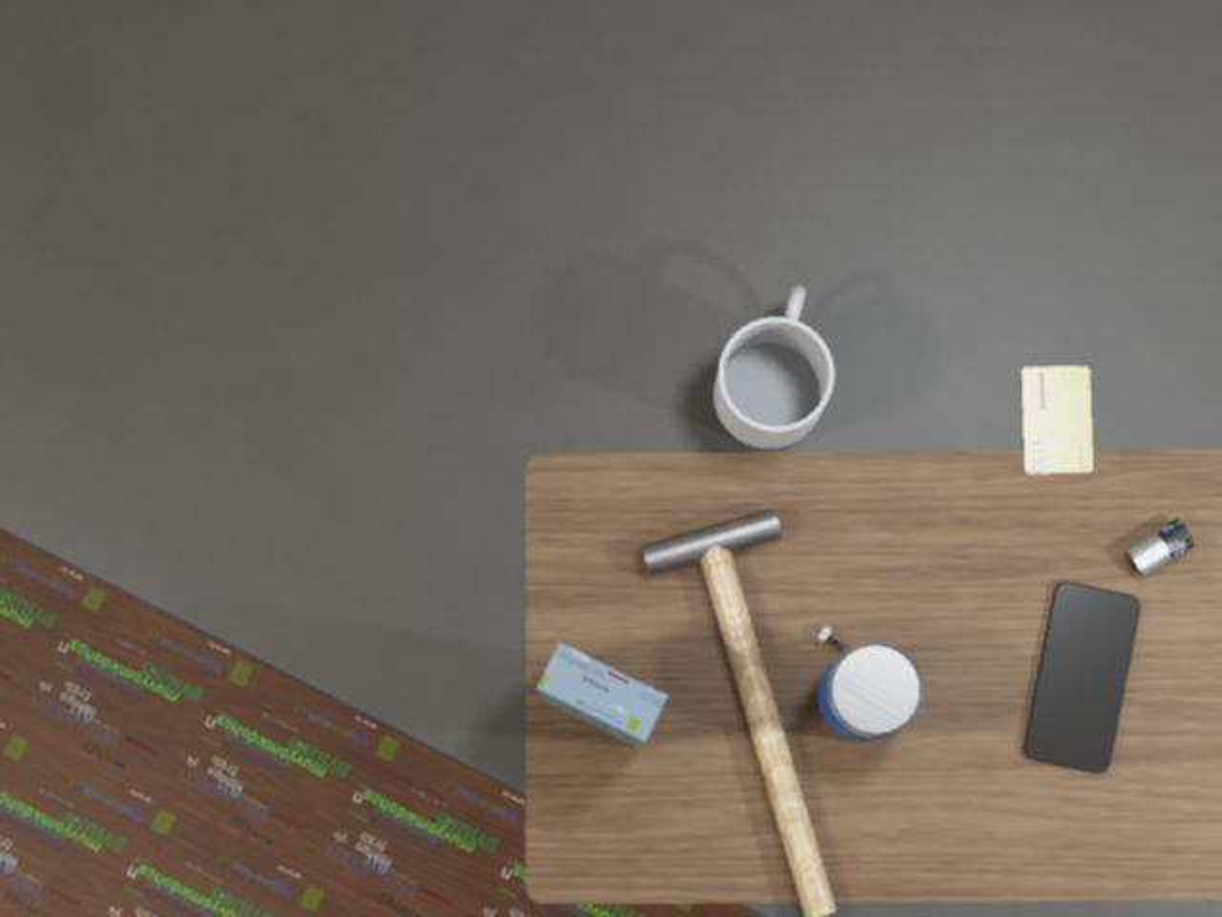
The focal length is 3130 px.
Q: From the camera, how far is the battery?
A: About 2.5 m
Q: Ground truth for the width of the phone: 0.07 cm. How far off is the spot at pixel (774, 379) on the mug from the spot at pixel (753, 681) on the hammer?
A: About 0.25 m
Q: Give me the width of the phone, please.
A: That 0.07 cm doesn't fit this picture. I'd estimate 0.07 m.
